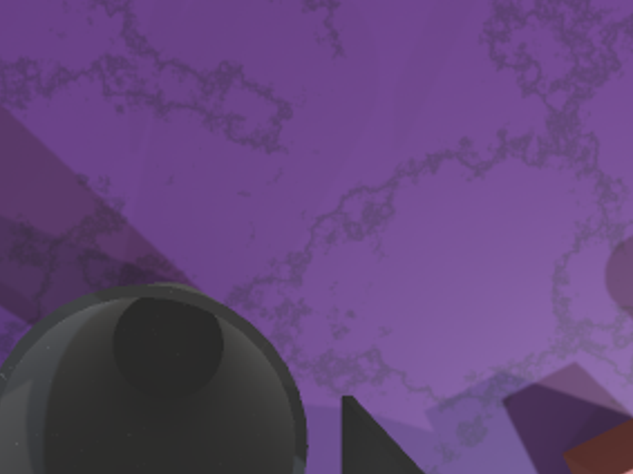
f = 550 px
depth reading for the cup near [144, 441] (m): 0.19
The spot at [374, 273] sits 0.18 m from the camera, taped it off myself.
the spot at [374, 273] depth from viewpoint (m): 0.18
